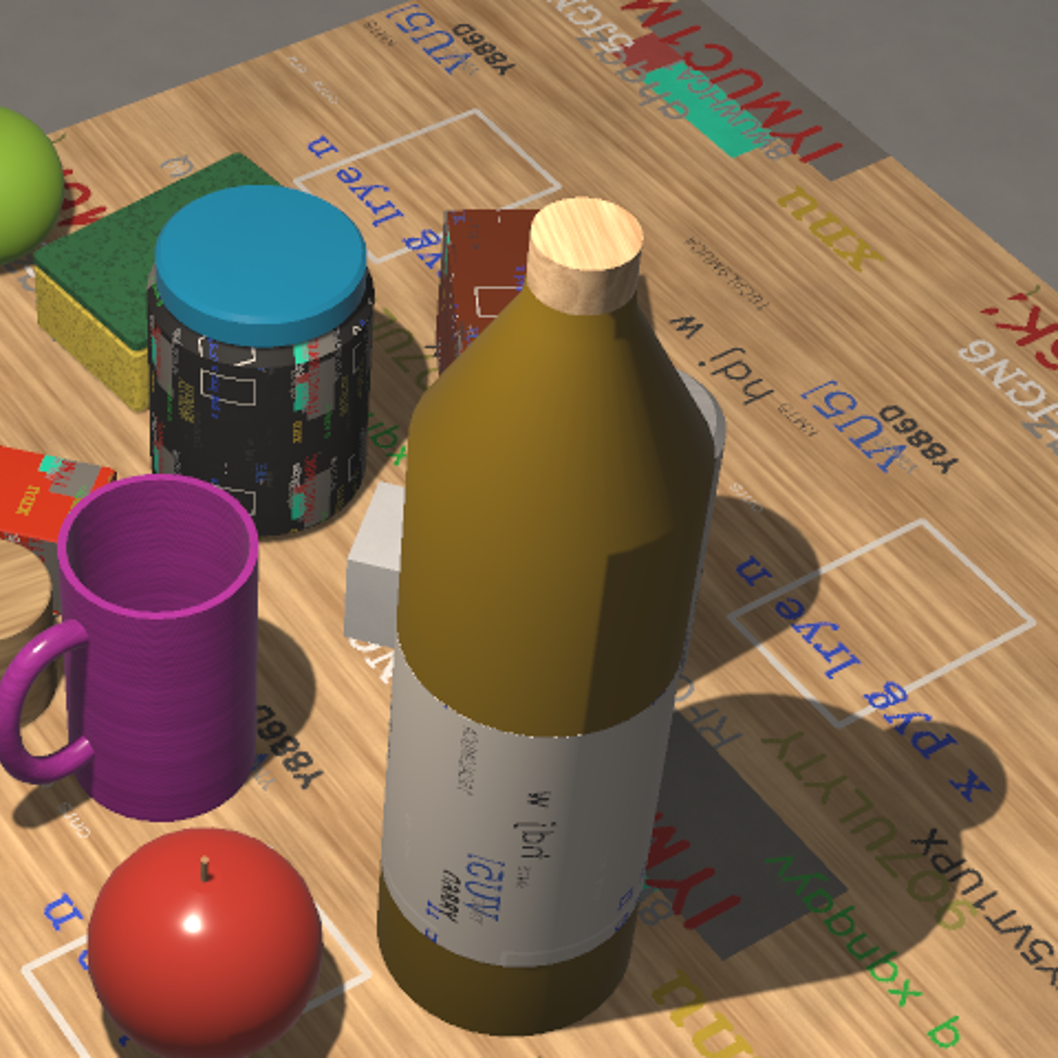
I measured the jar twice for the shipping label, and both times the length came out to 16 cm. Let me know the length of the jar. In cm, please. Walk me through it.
True size ~ 16.0 cm (given)
There's nothing to calculate: the length is 16.0 cm.
